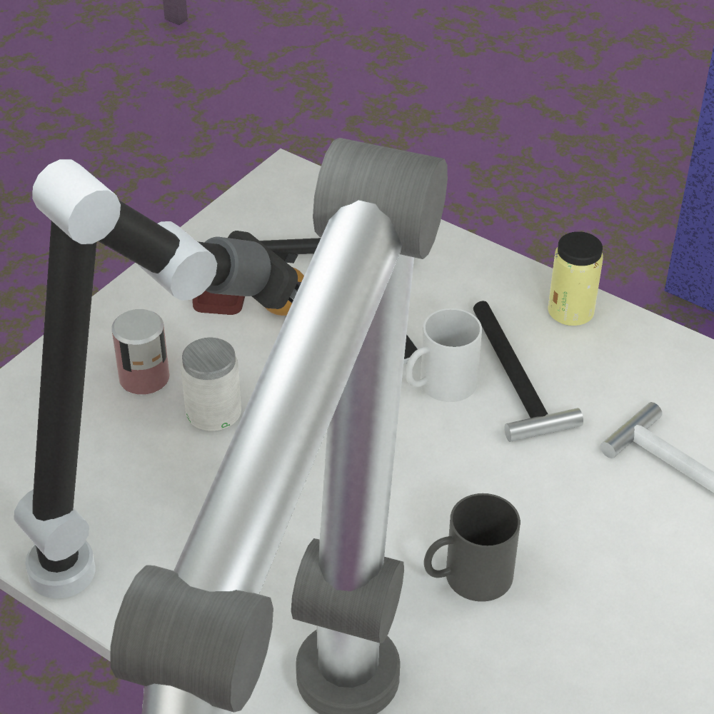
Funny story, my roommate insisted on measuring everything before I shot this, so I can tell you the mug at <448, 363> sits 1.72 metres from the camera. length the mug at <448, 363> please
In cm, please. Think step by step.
Distance from the camera = 172.0 cm (as stated)
Edges: (439, 400), (447, 308)
Span in the image = √((447 - 439)² + (400 - 308)²) = 92 px
Focal length ≈ 1480 px
Real span = distance from the camera · span in the image / focal length = 172.0 · 92 / 1480 = 10.7 cm
